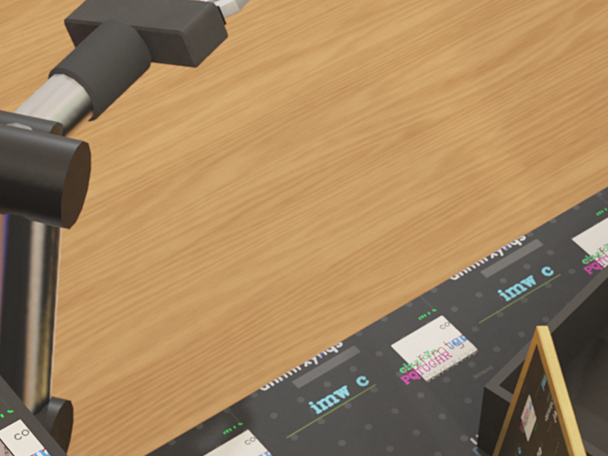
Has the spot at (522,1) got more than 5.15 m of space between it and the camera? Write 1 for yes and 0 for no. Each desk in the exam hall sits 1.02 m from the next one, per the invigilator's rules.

0

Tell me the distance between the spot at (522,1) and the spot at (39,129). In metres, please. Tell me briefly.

Roughly 1.83 m in a straight line.

